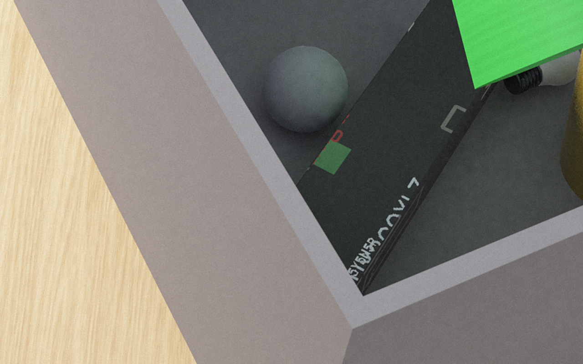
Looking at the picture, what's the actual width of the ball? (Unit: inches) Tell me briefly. Maybe 1.5 inches.
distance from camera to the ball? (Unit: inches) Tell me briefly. About 19.8 inches.
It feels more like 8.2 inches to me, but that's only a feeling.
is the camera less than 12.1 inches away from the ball no
